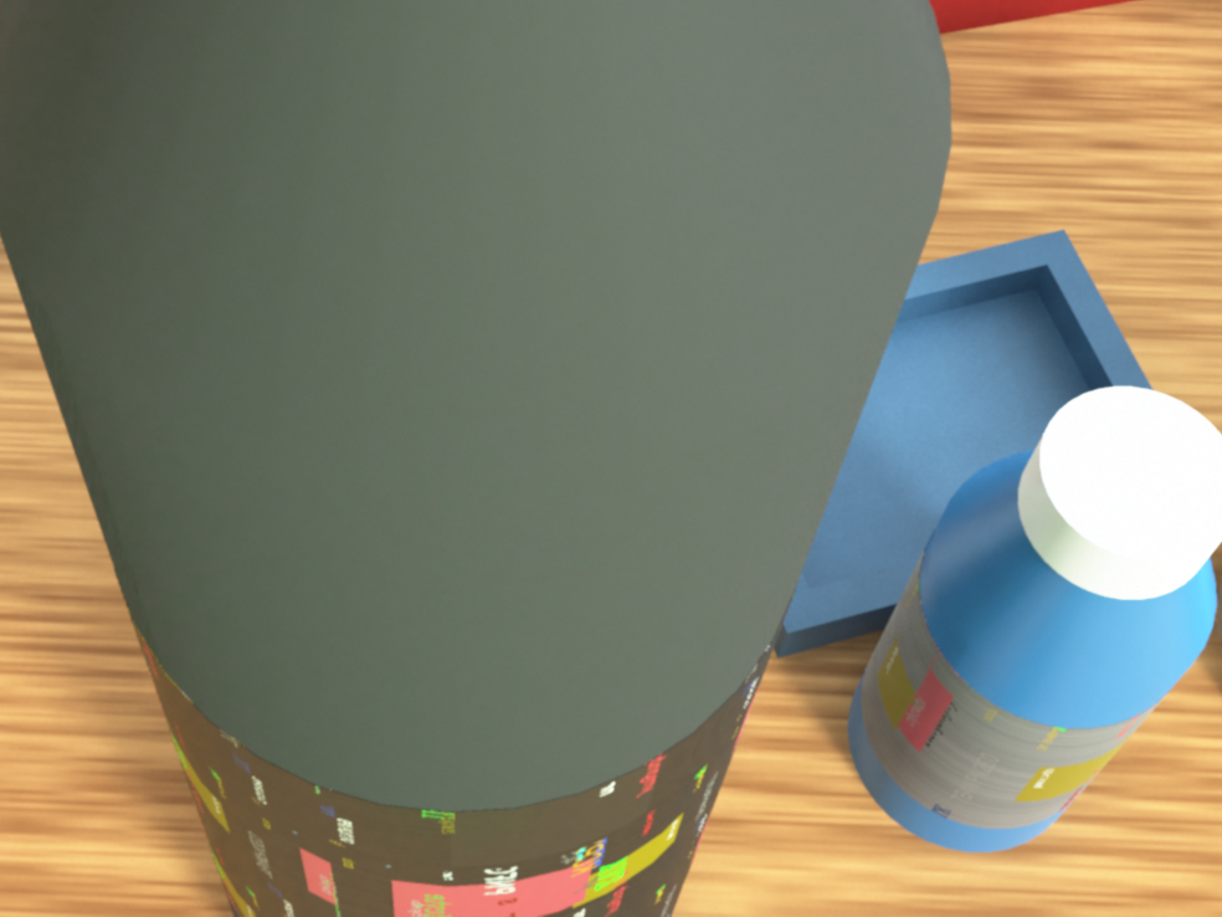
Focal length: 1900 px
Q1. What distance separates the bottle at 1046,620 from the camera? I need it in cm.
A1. 29.8 cm

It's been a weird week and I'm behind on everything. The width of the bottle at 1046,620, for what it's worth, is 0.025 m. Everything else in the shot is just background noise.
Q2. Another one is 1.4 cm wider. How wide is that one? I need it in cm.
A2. 3.9 cm

